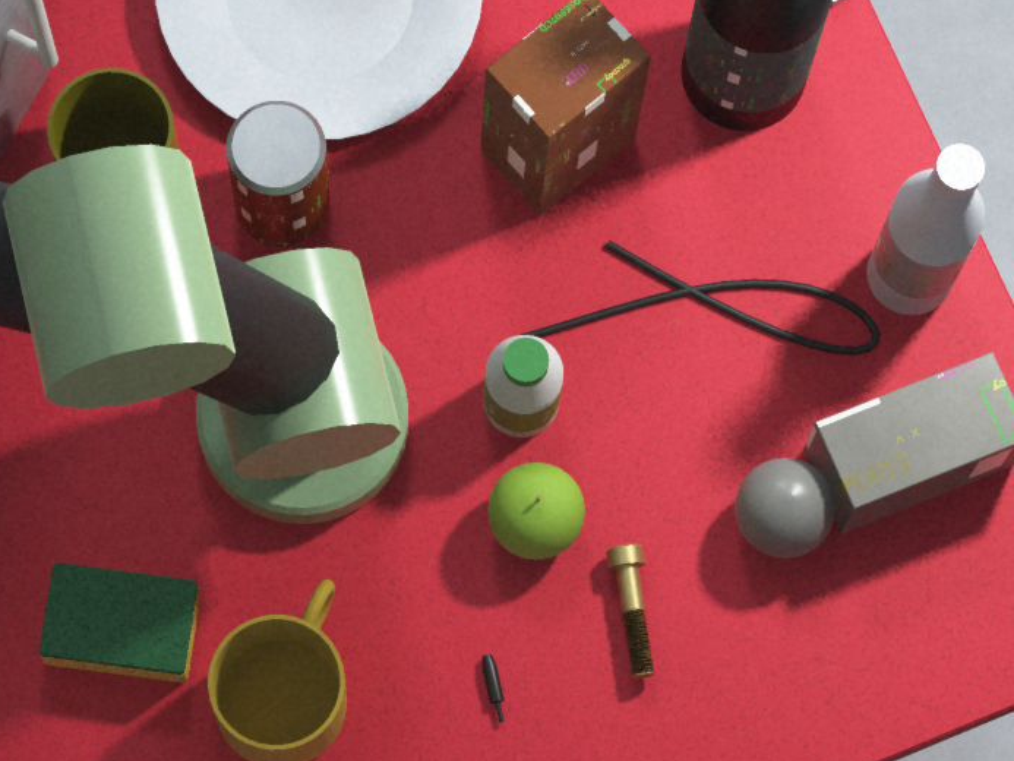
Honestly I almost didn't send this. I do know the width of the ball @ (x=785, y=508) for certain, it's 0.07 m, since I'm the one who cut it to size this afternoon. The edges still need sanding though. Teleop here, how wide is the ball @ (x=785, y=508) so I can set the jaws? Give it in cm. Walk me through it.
True size = 7.0 cm (given)
Answer: 7.0 cm
